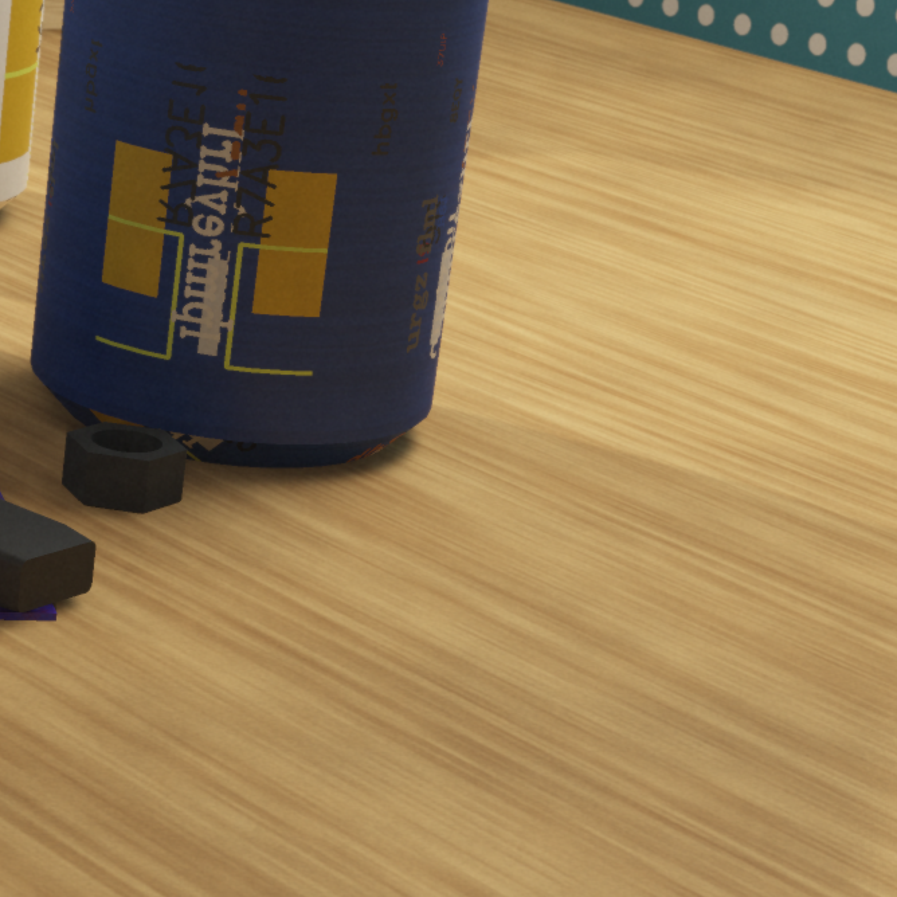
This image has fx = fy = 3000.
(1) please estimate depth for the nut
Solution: 44.5 cm.
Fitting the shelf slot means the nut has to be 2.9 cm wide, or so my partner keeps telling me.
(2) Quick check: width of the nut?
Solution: 1.8 cm.
